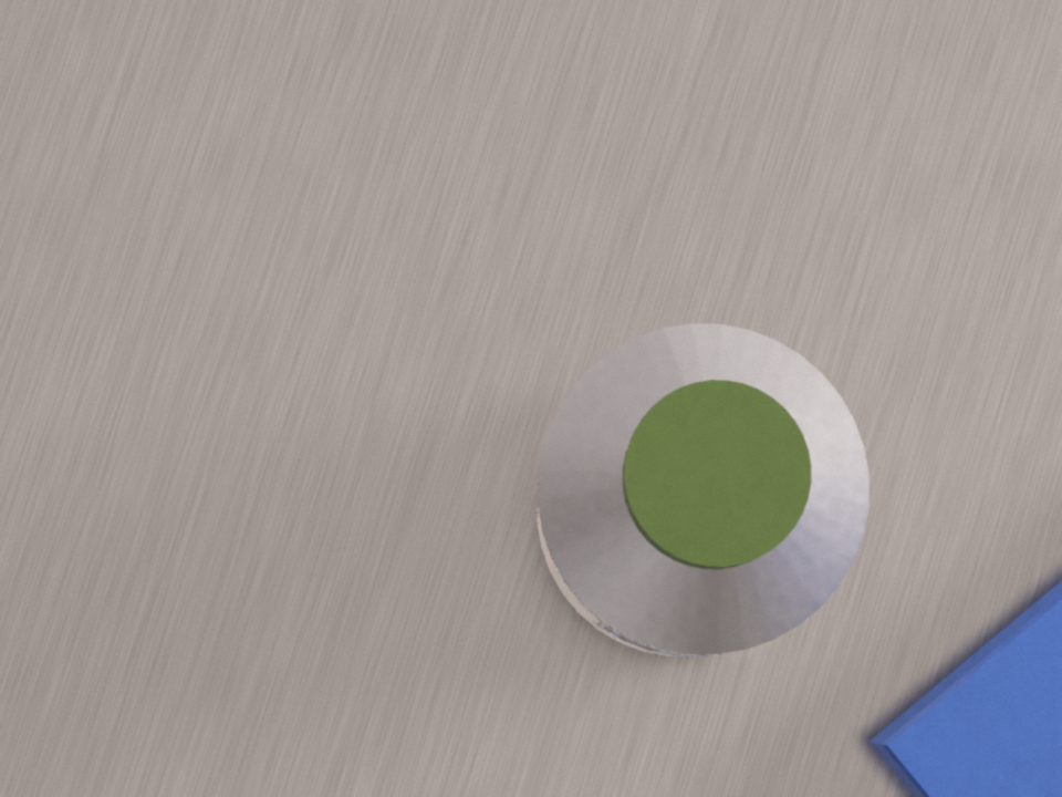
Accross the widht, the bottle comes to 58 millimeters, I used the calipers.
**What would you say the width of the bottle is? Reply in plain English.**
58 millimeters wide.

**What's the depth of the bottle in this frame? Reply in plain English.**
That's 471 millimeters.

